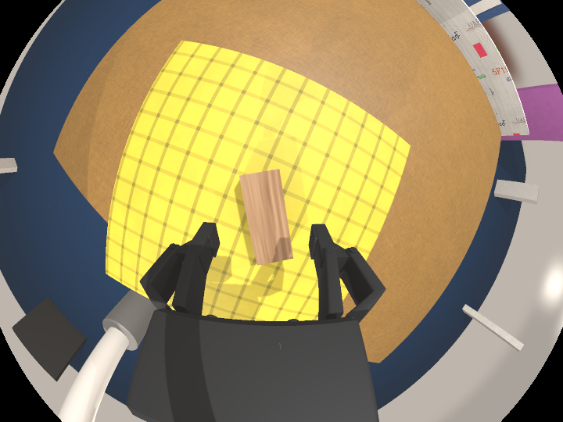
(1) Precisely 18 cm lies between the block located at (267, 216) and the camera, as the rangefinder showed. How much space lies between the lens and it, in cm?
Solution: 18 cm.
